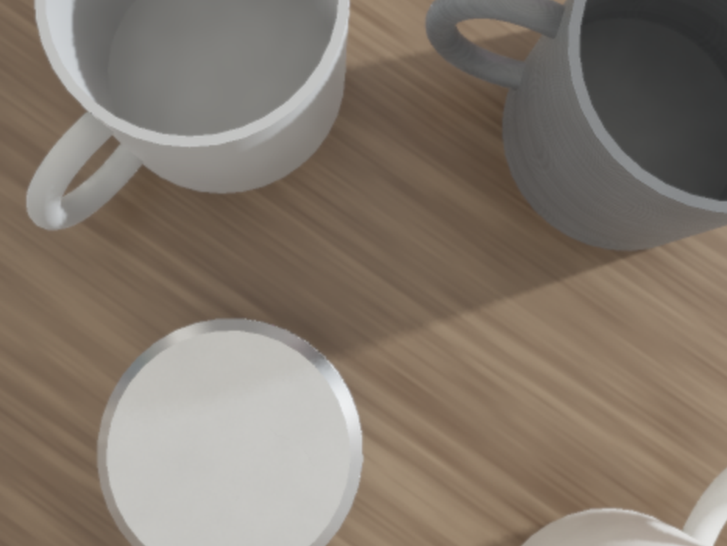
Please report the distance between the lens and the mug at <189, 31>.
34.6 cm
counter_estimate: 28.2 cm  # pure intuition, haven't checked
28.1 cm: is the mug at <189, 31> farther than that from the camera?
yep
